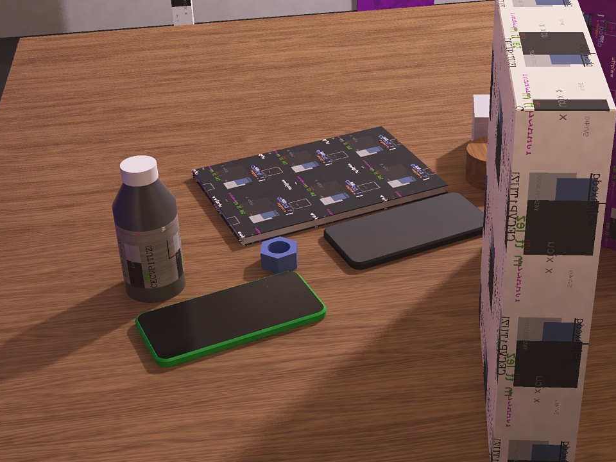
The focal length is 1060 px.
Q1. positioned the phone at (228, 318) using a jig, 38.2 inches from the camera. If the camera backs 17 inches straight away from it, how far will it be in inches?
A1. 55.2 inches

